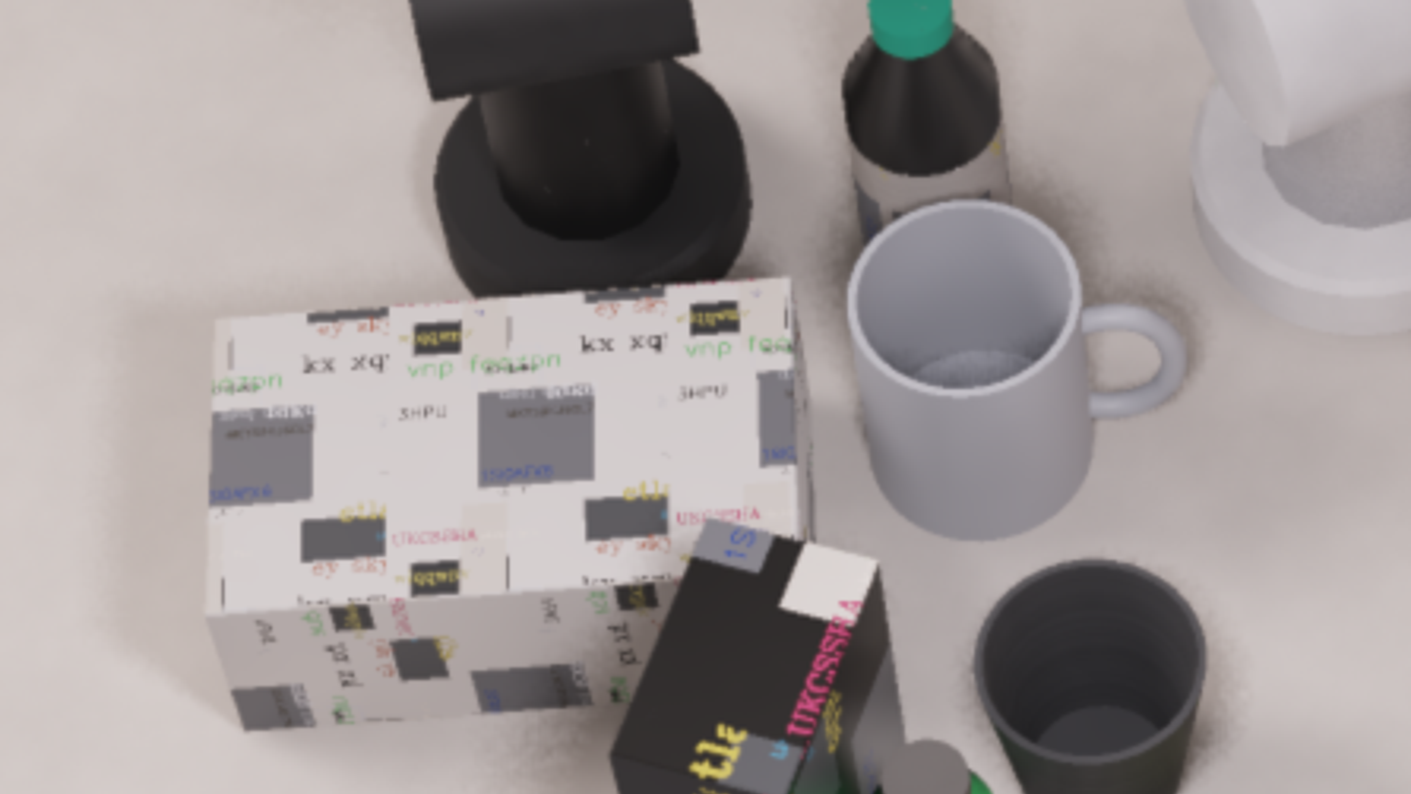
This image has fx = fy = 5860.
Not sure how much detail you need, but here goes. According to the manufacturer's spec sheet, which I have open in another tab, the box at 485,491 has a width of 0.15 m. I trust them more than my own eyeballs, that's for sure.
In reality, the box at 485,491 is 0.15 m wide.
